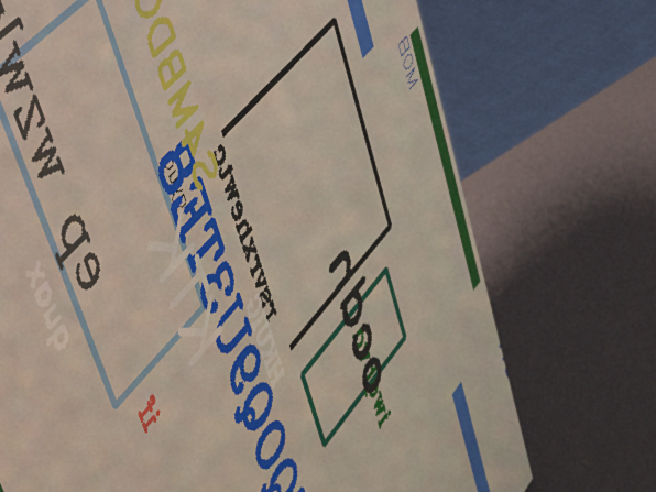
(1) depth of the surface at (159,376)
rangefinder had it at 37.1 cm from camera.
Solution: 37.1 cm
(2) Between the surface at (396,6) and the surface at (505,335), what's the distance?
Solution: 17.7 cm
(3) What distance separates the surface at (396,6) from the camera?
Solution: 44 cm
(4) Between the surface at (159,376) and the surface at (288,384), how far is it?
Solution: 4.9 cm
